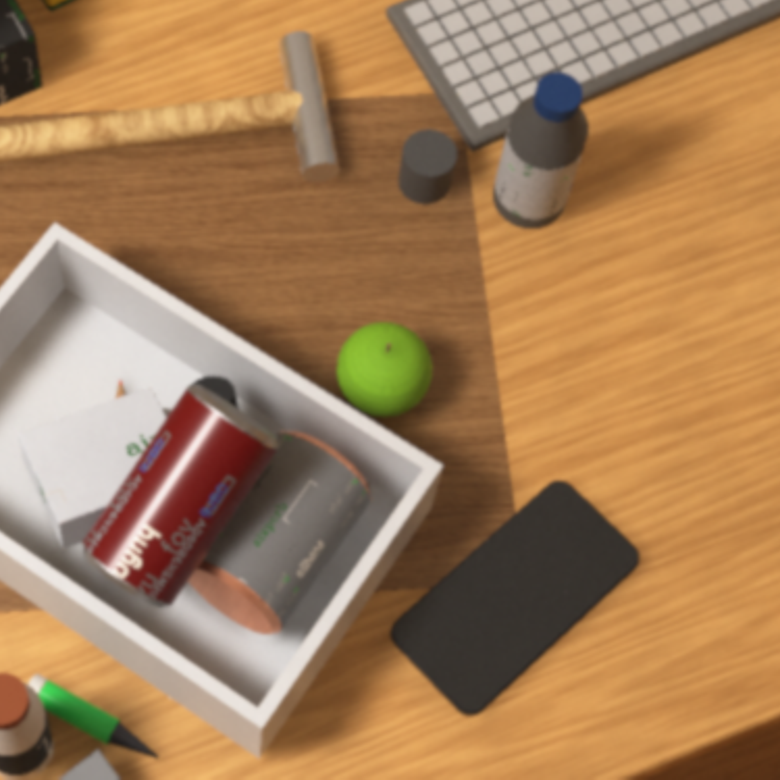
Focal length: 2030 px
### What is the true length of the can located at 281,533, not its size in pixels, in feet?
0.4 ft

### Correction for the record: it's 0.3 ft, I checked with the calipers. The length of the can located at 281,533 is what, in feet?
0.3 ft

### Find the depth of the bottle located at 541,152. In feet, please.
3.3 ft

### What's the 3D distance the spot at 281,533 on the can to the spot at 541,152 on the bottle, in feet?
0.8 ft

